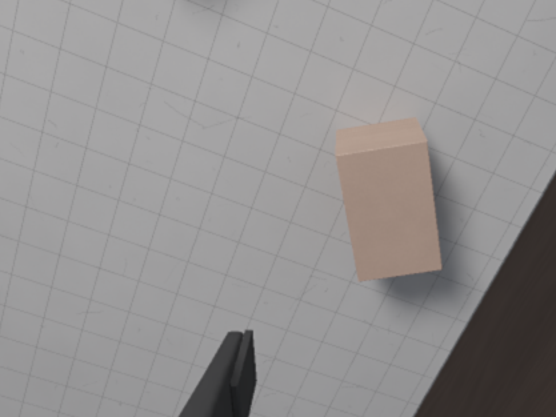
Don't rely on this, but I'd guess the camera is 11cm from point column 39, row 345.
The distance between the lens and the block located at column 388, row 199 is 23cm.
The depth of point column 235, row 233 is 29cm.
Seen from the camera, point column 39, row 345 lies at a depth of 33cm.
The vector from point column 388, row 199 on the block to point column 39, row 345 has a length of 22cm.
